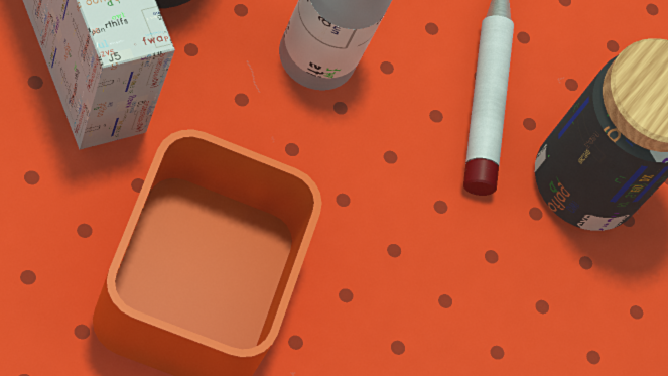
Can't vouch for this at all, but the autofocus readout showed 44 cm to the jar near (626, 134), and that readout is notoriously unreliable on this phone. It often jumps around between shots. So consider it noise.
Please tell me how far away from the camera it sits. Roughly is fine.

97 cm.

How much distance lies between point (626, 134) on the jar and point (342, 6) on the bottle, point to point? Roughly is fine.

16 cm.

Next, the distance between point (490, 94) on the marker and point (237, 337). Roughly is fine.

20 cm.

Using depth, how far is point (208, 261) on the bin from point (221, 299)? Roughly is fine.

2 cm.

